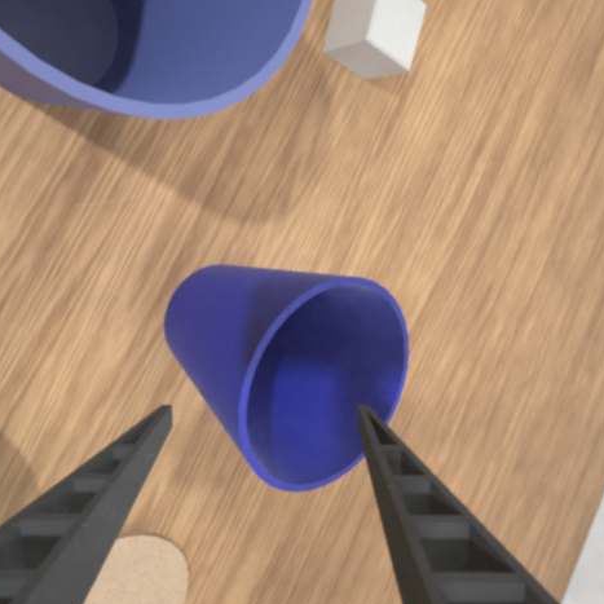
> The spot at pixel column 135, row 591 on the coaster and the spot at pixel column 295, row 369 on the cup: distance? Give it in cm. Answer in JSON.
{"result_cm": 15.2}
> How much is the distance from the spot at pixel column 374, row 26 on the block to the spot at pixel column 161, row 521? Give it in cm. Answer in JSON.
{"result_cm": 28.7}
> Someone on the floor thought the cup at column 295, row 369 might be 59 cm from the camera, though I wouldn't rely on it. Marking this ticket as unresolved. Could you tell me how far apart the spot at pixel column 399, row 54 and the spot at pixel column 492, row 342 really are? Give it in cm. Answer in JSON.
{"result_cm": 30}
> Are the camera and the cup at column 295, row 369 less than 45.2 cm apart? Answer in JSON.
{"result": true}
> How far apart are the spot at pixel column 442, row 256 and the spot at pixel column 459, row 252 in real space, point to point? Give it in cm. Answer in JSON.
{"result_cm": 2.3}
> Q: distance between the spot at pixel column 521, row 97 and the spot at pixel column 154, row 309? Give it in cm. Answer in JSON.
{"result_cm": 34.9}
